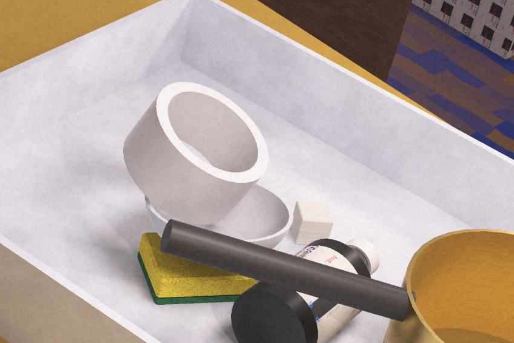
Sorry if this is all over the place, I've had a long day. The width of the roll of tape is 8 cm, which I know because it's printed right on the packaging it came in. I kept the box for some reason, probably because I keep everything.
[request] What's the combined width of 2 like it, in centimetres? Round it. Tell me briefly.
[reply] That would be 16 cm.
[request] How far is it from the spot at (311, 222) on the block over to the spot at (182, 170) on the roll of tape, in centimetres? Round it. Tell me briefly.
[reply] I get 14 cm.
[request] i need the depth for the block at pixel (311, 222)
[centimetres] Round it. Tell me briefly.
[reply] That's 94 cm.
